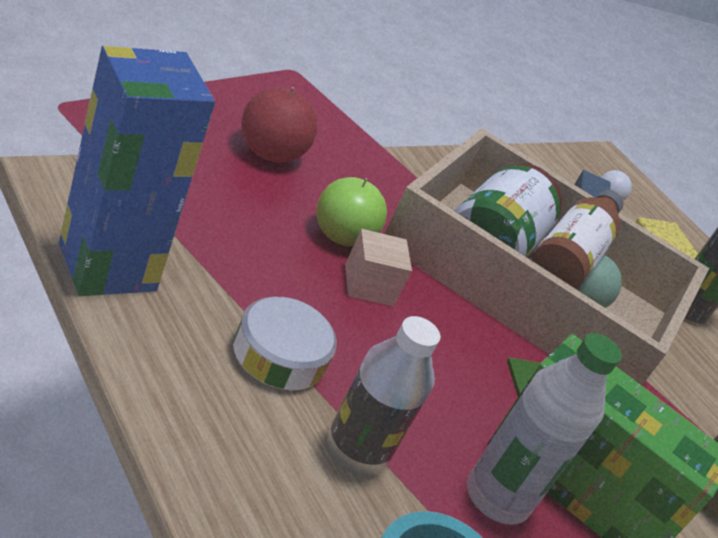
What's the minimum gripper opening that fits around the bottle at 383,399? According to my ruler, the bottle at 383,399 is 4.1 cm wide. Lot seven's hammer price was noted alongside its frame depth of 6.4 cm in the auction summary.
4.1 cm
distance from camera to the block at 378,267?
~71.1 cm
